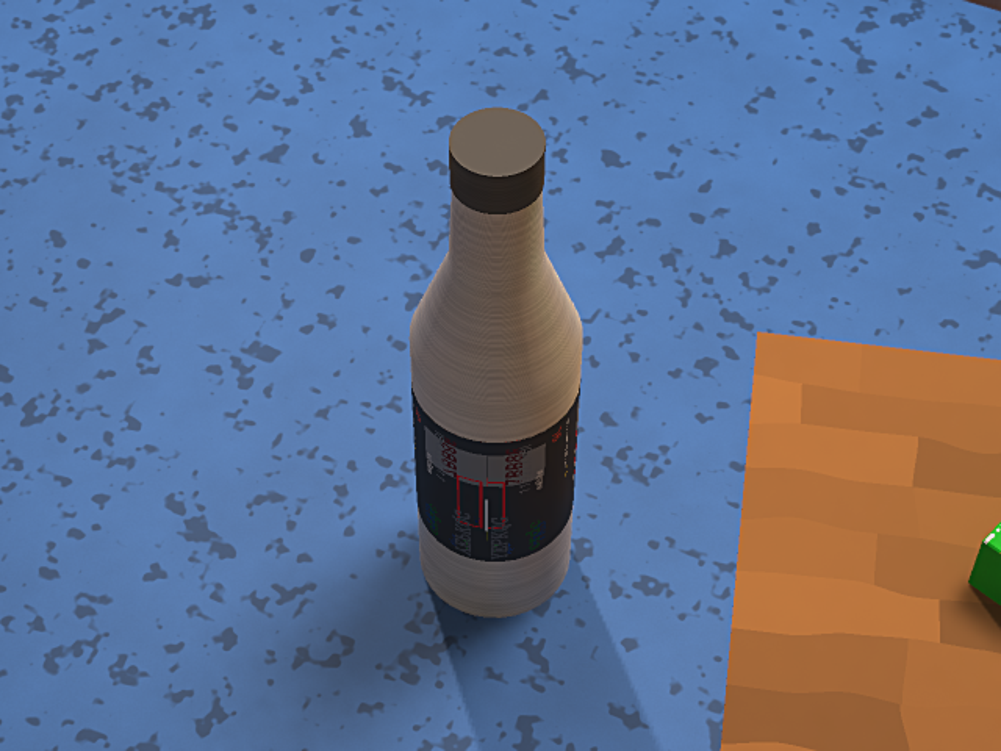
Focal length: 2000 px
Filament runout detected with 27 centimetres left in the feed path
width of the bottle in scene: 5.8 centimetres
